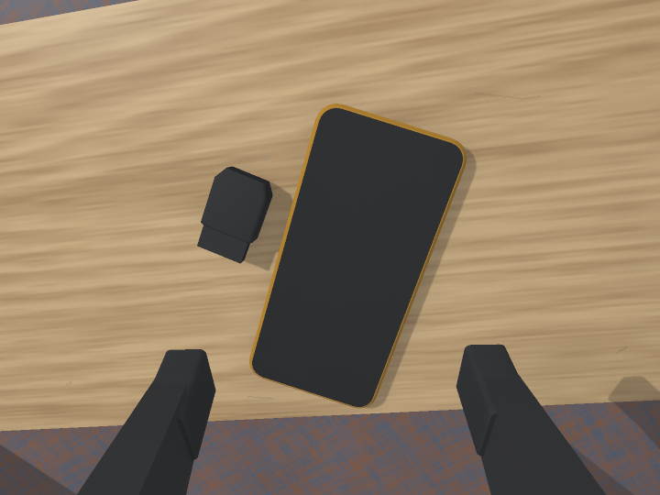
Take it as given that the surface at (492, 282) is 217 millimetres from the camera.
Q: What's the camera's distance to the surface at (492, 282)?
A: 217 millimetres.
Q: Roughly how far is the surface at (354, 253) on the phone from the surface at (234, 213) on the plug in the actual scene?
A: Roughly 63 millimetres.
